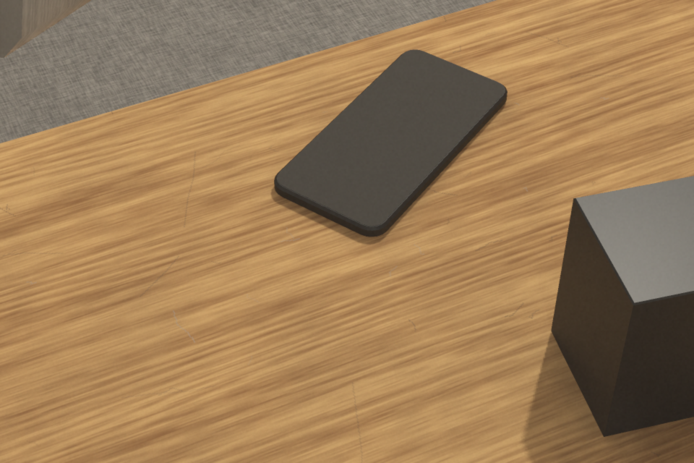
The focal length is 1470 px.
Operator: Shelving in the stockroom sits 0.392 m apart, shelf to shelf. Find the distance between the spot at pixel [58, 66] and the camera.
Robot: 1.878 m
